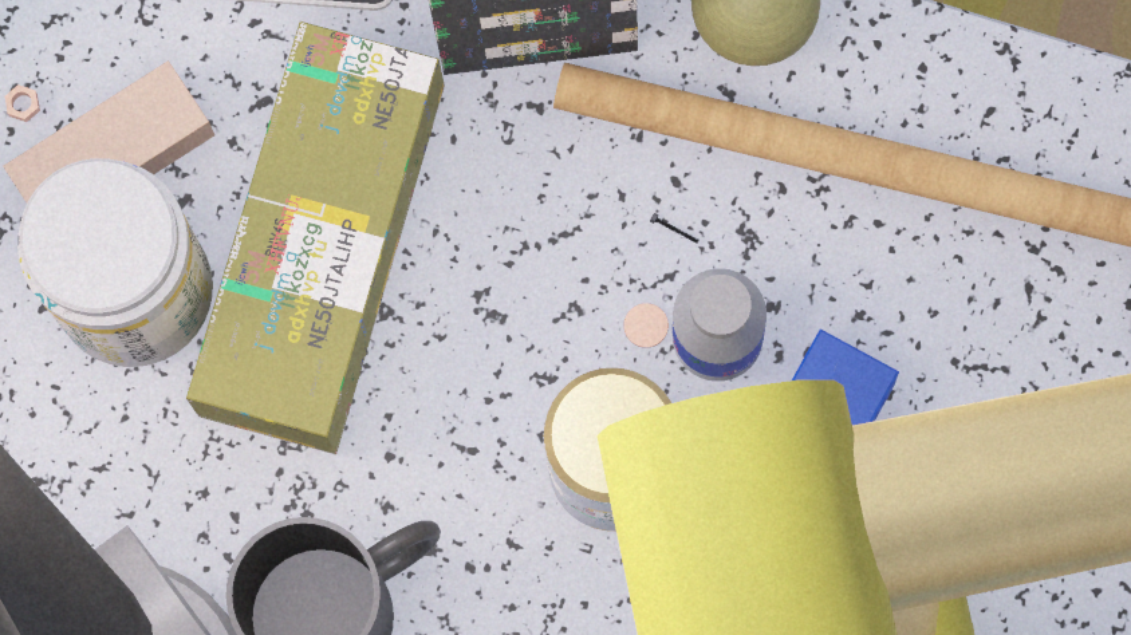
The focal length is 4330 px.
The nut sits 2.24 m from the camera.
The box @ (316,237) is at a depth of 2.17 m.
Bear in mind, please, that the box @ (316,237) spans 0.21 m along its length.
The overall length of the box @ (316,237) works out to 0.21 m.
